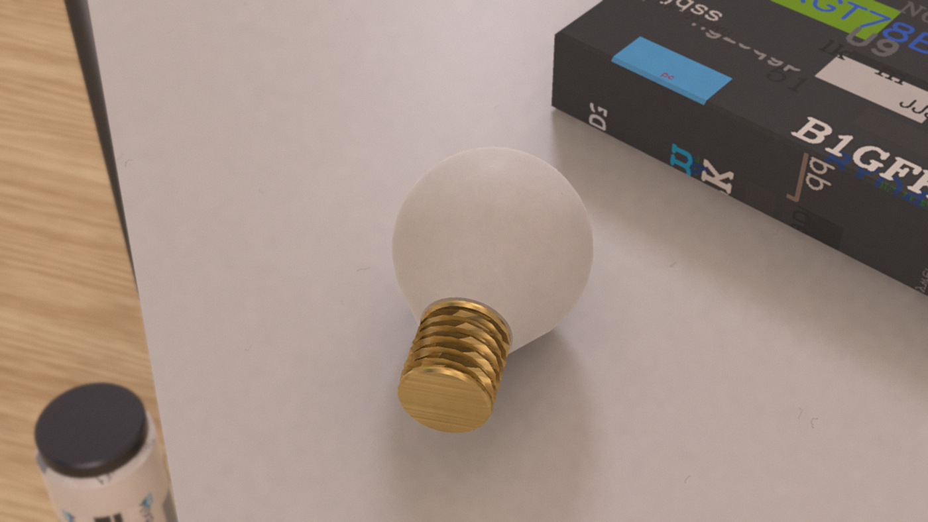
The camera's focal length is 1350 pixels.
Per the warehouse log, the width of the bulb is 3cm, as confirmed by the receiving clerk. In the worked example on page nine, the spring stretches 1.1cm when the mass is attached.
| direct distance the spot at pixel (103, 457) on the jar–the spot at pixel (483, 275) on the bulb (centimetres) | 62 |
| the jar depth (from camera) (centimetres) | 78 |
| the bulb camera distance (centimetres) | 21 |
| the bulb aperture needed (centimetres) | 3 |
